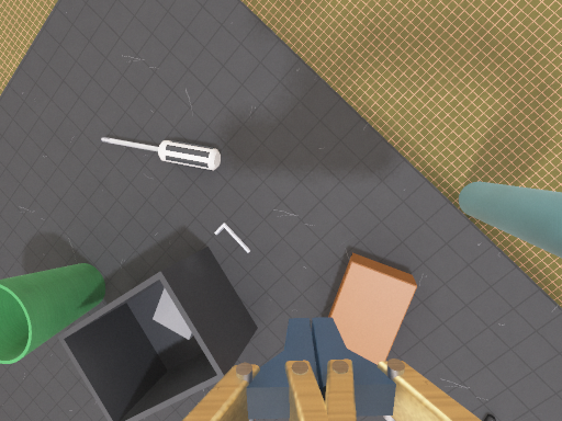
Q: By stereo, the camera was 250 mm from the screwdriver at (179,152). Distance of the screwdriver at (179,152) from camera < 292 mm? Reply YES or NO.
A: YES
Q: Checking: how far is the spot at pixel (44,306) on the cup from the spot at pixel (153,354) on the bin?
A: 95 mm
